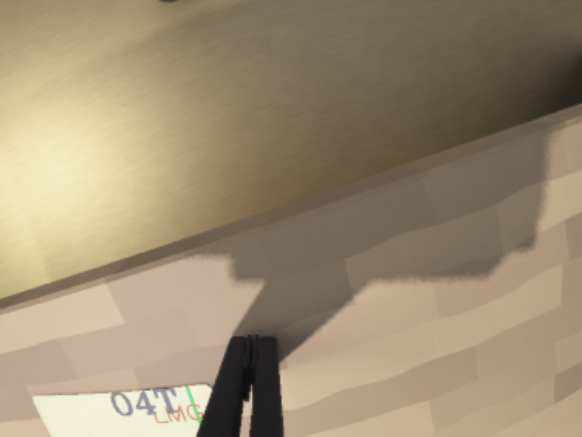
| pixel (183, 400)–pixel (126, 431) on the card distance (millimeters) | 34 |
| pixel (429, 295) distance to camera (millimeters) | 146 |
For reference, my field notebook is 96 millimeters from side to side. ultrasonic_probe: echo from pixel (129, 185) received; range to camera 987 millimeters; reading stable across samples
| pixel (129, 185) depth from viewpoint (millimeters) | 987 |
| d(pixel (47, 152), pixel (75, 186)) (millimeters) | 121 |
